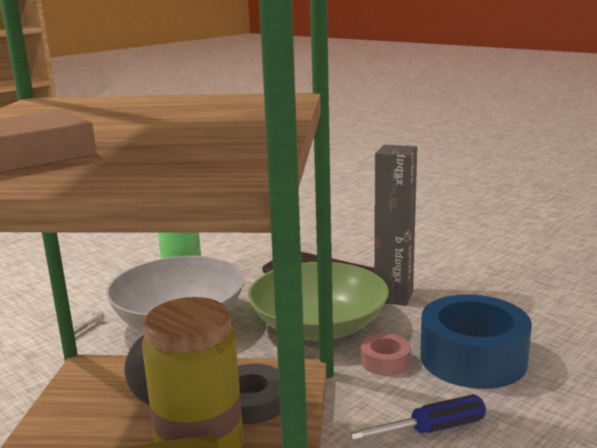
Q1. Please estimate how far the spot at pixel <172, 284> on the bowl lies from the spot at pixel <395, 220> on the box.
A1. It comes to 0.291 m.

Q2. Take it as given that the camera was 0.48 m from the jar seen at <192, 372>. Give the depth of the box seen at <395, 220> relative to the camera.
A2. 0.764 m.

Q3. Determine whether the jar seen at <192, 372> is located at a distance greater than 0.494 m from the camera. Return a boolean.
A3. False

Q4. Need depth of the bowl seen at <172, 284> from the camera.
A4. 0.821 m from the camera.

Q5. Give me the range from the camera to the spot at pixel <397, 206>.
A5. 0.758 m from the camera.

